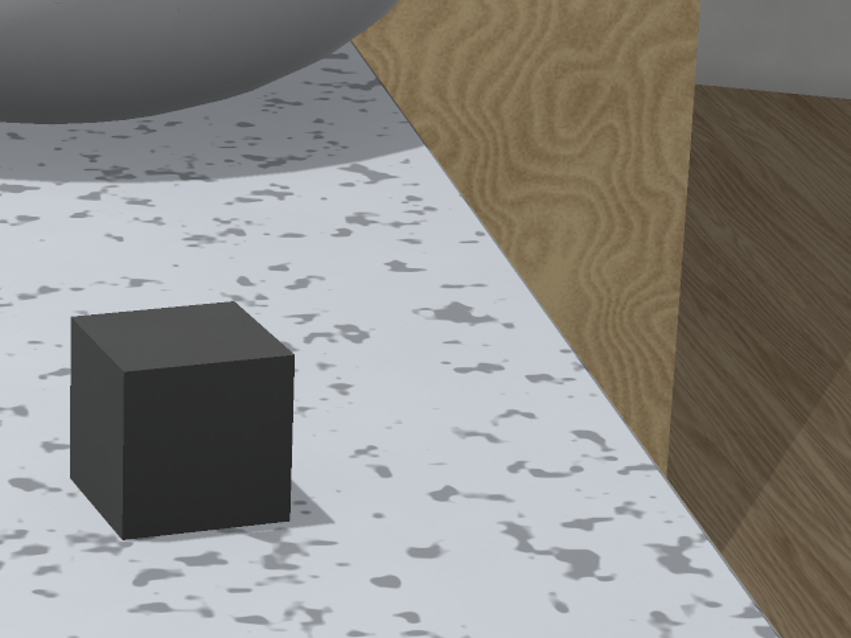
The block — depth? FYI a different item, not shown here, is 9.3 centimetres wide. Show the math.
Physical span ~ 3.7 cm
Opposite edges: (70, 420), (292, 420)
Span in pixels = 292 - 70 = 222 px
Focal length ~ 3300 px
Depth = focal length * physical span / span in pixels = 3300 * 3.7 / 222 = 55.0 cm
